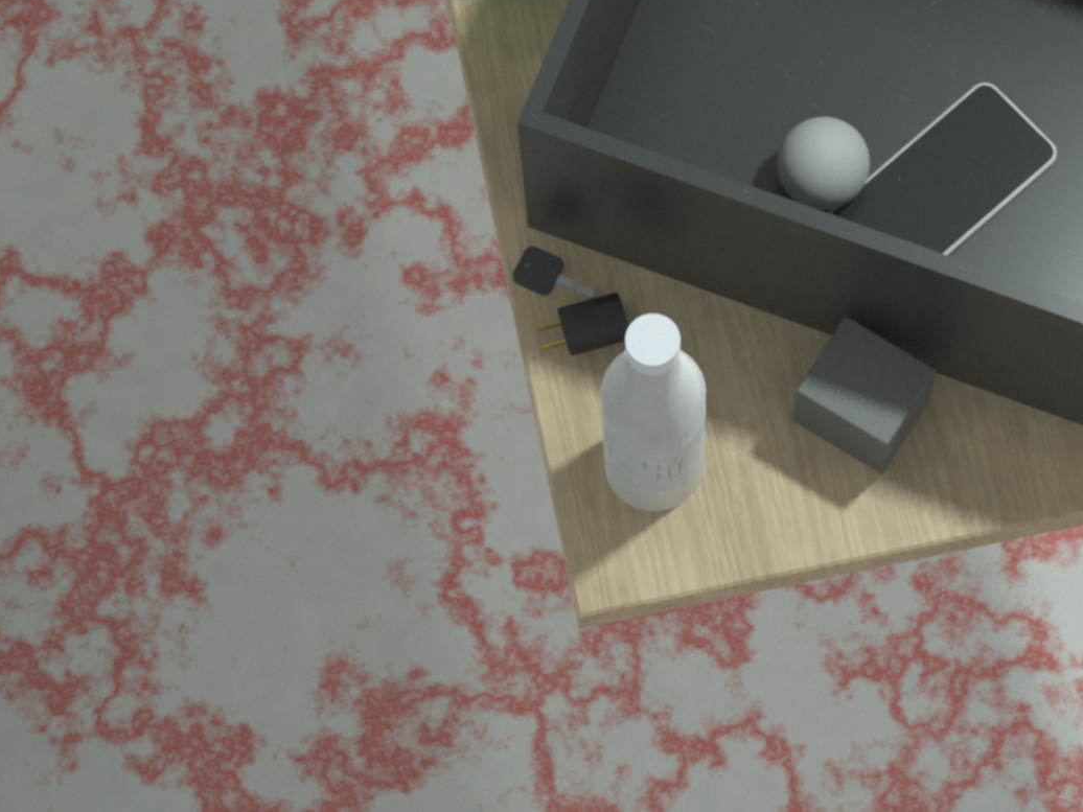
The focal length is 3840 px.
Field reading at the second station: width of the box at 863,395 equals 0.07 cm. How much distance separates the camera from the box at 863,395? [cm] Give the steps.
0.07 cm can't be right, so I'll go by the picture.
Real size ≈ 6.9 cm
Edges: (813, 365), (913, 424)
Size in the image = √((913 − 813)² + (424 − 365)²) = 116 px
Depth = focal length × real size / size in the image = 3840 × 6.9 / 116 = 228.4 cm
